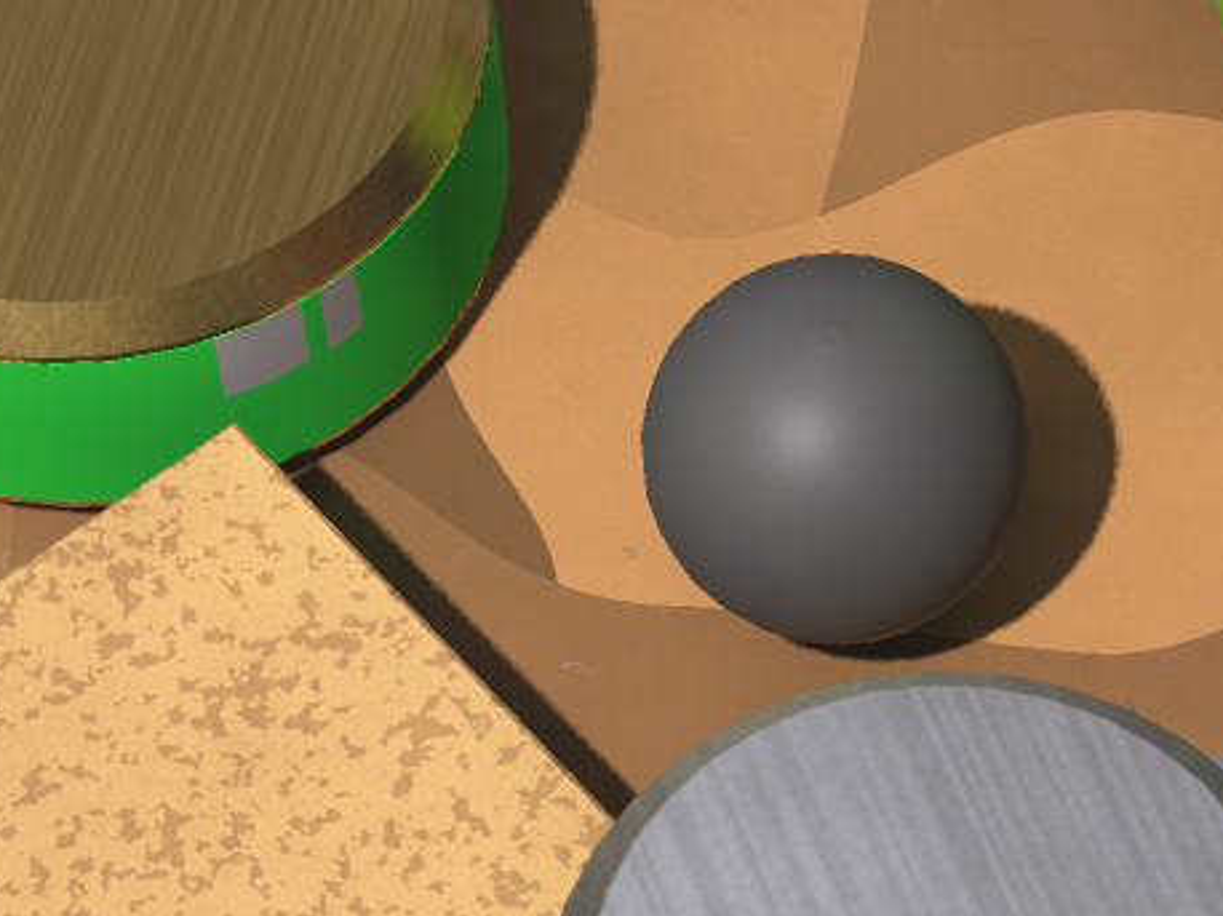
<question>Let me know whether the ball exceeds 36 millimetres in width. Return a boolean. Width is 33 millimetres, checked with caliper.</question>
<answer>False</answer>
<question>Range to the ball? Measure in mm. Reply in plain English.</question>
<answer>Measured from the camera, the ball is 620 millimetres away.</answer>
